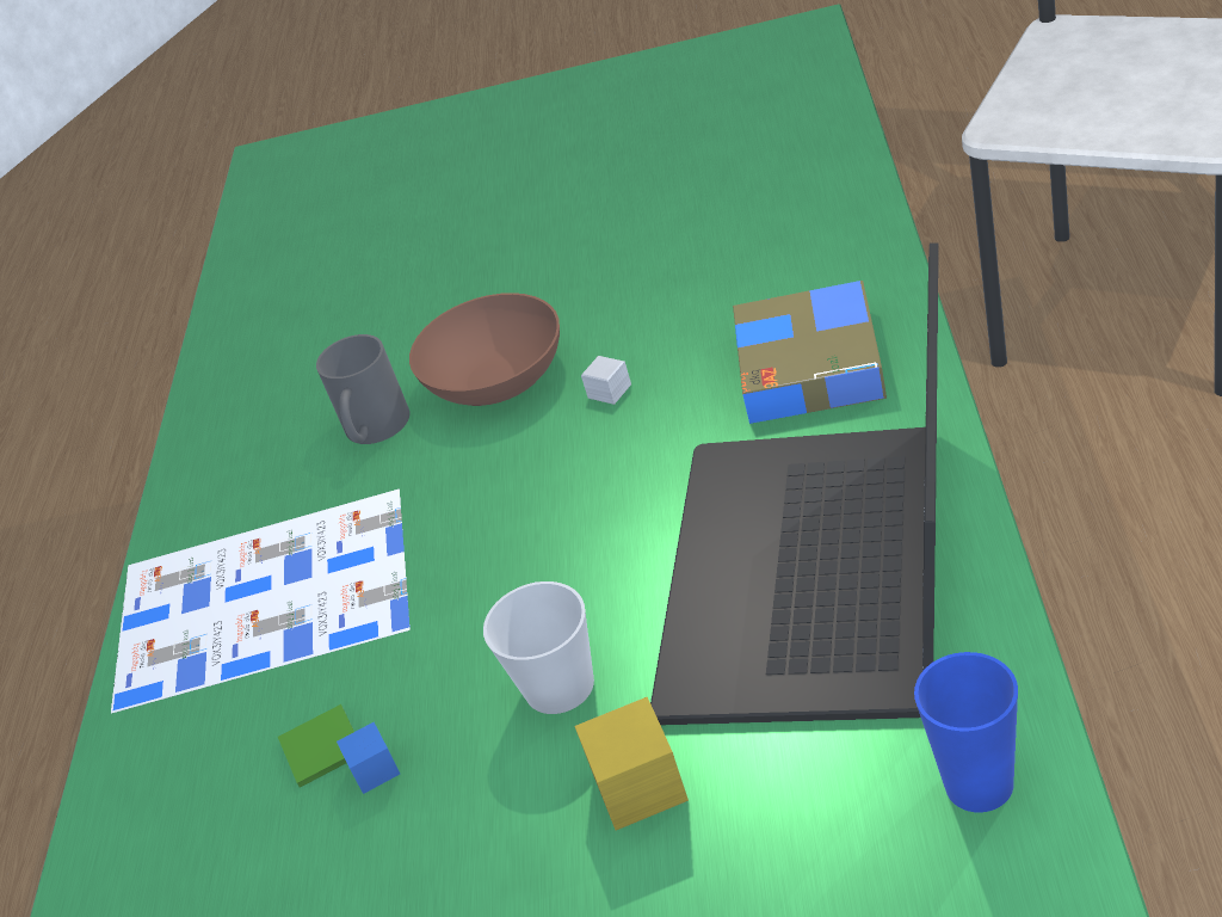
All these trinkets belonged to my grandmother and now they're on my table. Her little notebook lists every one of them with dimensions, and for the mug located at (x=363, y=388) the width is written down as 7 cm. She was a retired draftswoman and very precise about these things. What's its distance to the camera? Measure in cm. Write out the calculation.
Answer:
Actual size = 7.0 cm, as given
Endpoints: (332, 402), (393, 376)
Size in the image = sqrt((393 - 332)^2 + (402 - 376)^2) = 66 px
Focal length ≈ 1640 px
Depth = focal length * actual size / size in the image = 1640 * 7.0 / 66 = 173.9 cm
